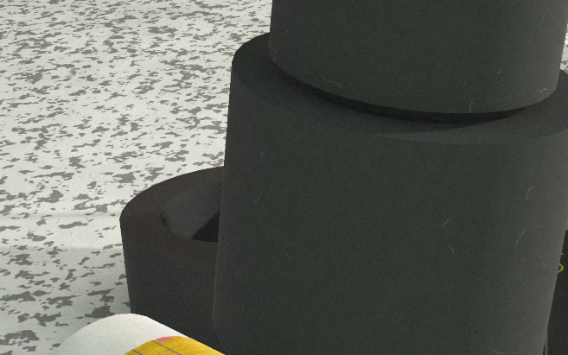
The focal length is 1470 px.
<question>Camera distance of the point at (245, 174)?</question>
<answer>Roughly 262 mm</answer>
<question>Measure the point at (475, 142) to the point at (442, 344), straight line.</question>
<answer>Roughly 38 mm</answer>
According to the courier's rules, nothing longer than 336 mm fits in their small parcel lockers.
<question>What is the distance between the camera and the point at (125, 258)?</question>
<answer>Roughly 656 mm</answer>
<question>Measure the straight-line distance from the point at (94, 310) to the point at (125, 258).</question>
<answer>Roughly 45 mm</answer>
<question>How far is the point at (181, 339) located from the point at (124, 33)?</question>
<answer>Roughly 800 mm</answer>
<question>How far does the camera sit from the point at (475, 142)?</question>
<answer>Roughly 244 mm</answer>
